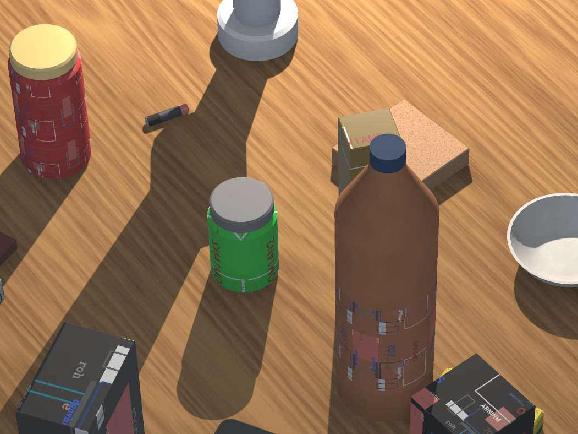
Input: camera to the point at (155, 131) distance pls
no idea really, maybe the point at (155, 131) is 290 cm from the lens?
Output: Maybe 252 cm.
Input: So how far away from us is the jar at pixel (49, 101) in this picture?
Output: It's about 239 cm away.
